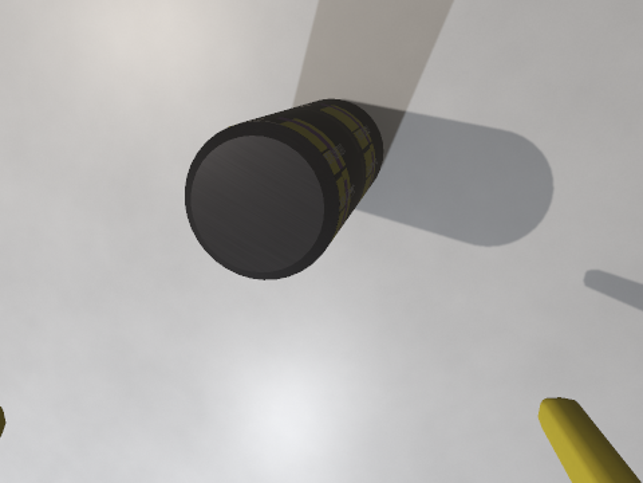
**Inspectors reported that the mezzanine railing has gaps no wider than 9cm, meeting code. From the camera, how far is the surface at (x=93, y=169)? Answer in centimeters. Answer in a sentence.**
I'd say 36.1cm.

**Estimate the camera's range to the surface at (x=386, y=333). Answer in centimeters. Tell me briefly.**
Somewhere near 35.1cm.

